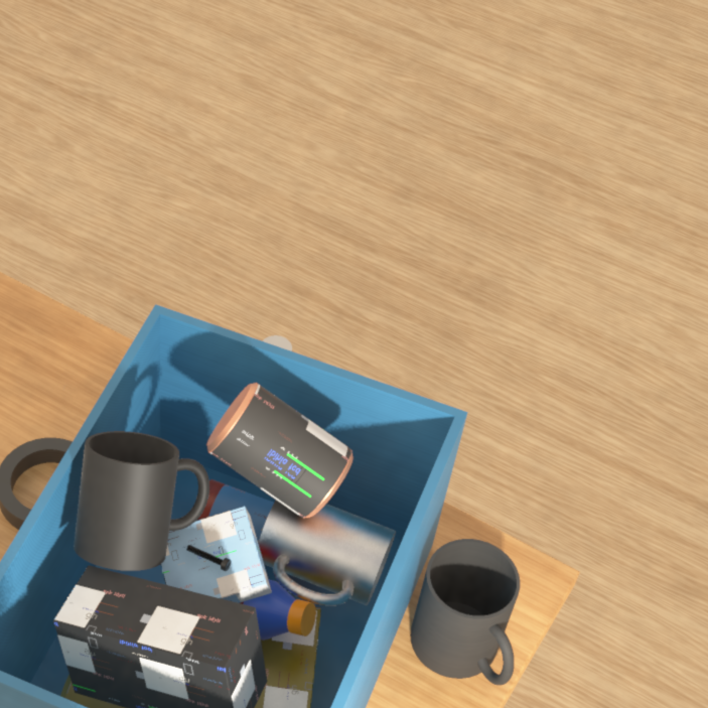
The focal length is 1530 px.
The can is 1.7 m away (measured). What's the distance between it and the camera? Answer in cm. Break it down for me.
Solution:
Distance from the camera = 170.0 cm (your figure)
So the depth is 170.0 cm.
